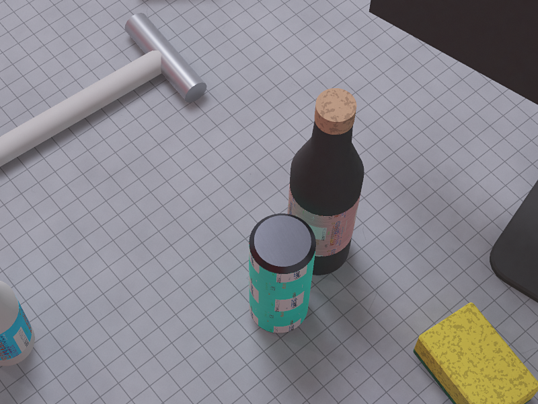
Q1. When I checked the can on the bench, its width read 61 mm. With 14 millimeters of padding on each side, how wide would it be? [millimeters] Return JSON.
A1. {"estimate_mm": 89}

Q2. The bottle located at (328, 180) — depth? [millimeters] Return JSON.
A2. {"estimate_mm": 915}

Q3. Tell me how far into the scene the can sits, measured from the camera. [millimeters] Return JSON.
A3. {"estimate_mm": 907}

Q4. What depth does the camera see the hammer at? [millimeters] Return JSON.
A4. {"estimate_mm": 1159}

